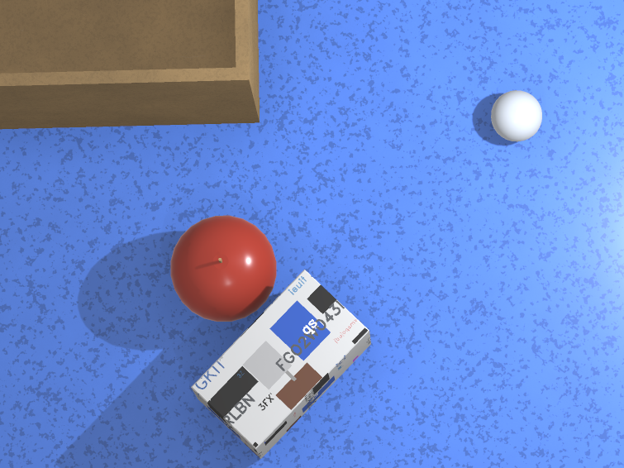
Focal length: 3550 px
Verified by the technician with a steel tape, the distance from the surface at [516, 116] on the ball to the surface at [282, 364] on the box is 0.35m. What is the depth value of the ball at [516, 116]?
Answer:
Around 3.55m.
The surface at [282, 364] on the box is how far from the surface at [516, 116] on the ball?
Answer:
0.35m.
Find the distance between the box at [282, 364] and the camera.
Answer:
Around 3.47m.
